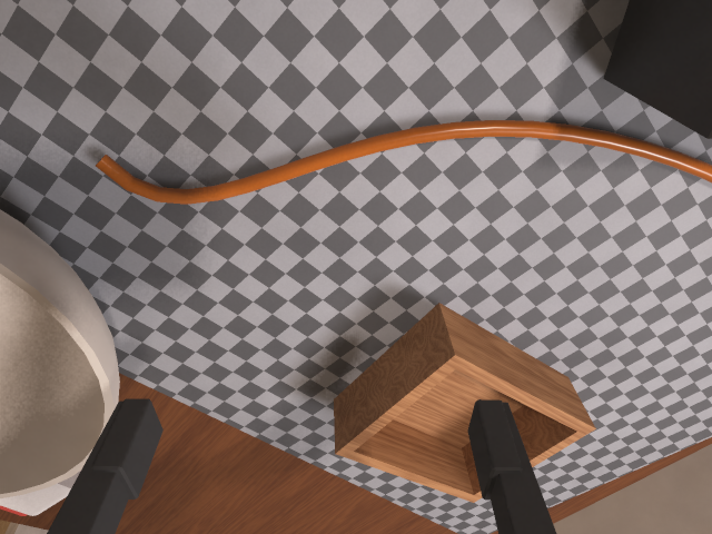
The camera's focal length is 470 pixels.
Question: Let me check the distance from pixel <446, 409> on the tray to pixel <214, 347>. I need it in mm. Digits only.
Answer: 124

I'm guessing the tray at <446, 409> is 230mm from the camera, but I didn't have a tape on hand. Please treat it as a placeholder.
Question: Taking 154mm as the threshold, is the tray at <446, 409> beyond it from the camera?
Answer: Yes

